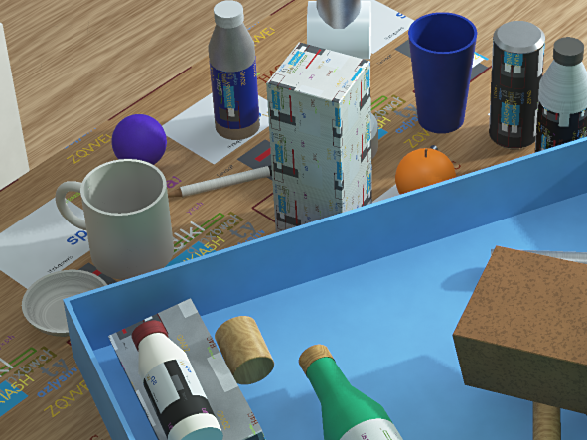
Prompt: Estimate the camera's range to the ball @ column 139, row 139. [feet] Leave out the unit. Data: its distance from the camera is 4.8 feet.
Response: 4.8

